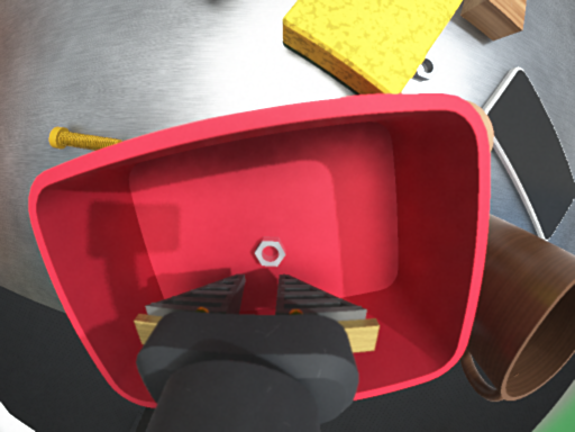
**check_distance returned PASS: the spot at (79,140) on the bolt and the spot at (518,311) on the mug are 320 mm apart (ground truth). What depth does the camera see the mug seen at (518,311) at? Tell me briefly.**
The camera is 107 mm from the mug seen at (518,311).

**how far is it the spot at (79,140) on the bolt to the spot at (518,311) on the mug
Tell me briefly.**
That's given as 320 mm.

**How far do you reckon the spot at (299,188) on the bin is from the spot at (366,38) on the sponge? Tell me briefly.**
It comes to 111 mm.

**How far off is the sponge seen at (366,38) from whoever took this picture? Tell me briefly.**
It's 131 mm away.

